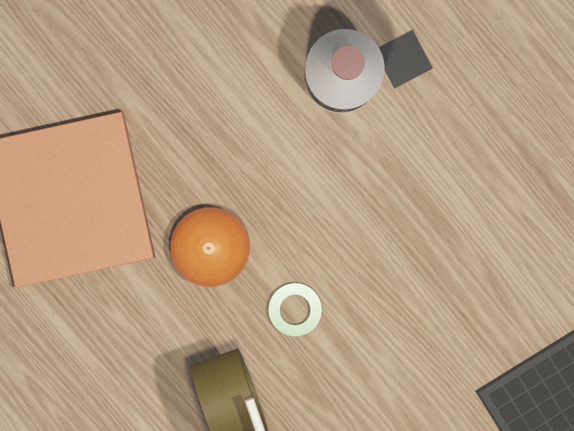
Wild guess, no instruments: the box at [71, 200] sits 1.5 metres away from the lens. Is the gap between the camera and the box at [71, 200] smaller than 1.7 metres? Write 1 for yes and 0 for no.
0

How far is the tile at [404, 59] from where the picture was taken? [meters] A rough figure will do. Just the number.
2.2

